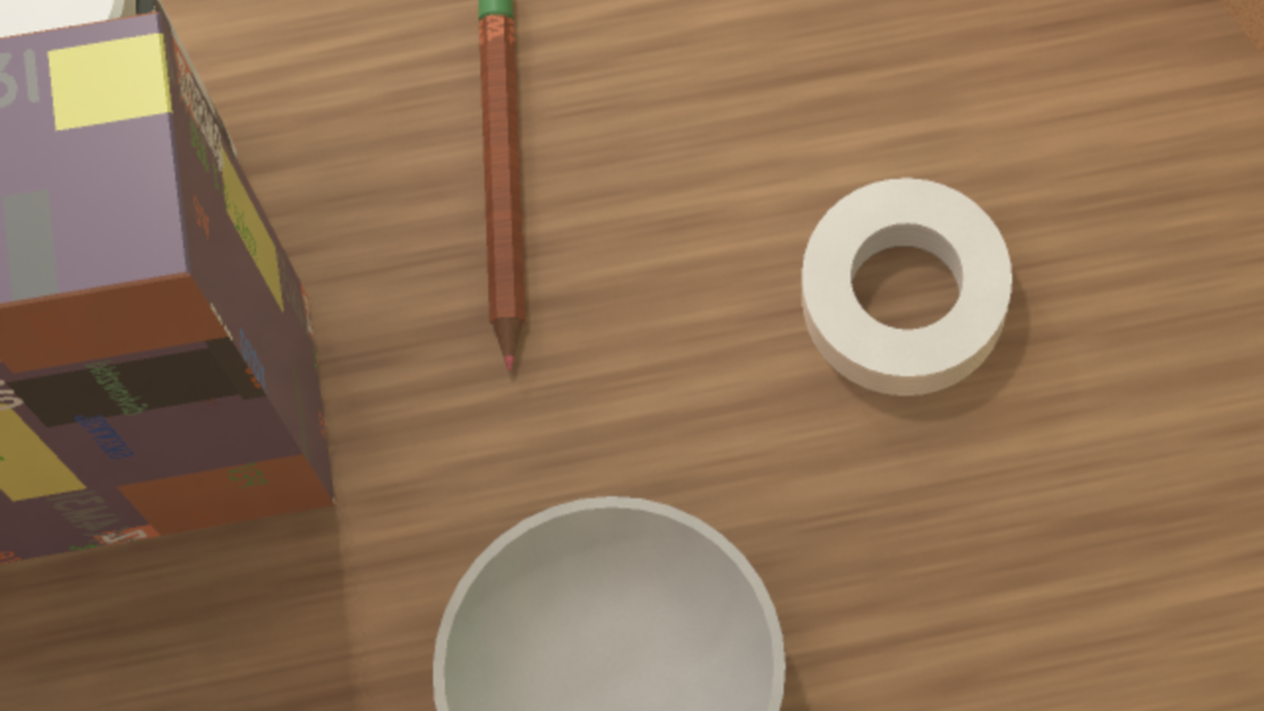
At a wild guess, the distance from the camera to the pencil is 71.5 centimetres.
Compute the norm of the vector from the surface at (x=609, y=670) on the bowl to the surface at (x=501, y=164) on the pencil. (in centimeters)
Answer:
15.1
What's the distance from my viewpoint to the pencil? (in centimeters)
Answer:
79.8
